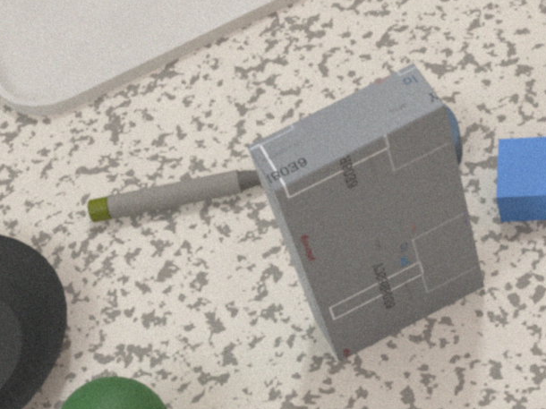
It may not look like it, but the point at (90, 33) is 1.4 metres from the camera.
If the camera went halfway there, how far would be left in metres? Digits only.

0.7

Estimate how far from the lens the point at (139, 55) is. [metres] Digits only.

1.368

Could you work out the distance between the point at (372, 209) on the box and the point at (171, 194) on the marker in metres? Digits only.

0.272

